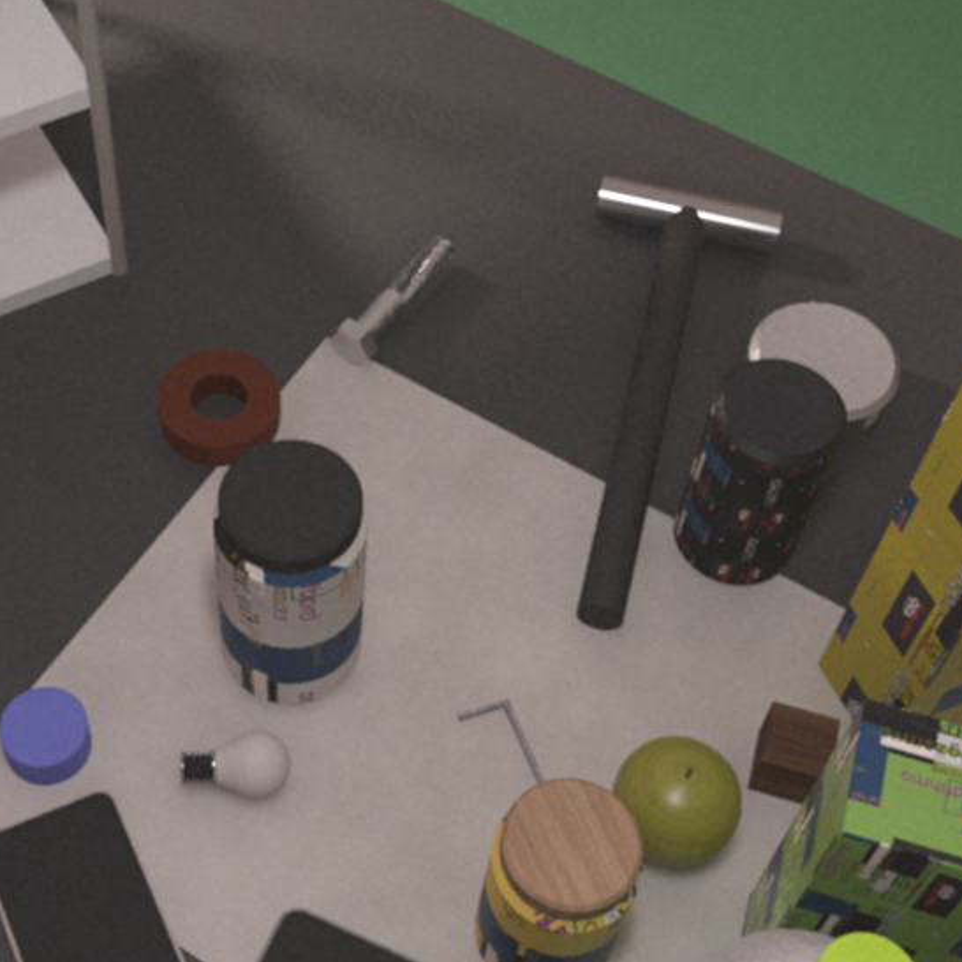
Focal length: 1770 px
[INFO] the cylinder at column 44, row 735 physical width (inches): 1.7
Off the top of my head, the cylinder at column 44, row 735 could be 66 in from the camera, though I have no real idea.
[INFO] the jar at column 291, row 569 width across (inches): 2.7
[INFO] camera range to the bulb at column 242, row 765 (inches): 33.4
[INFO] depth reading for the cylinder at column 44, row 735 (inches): 33.9
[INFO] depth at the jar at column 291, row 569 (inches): 31.1
